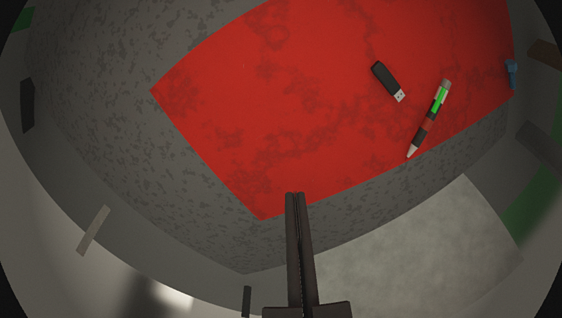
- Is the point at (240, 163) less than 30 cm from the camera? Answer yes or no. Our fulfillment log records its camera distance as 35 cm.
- No.
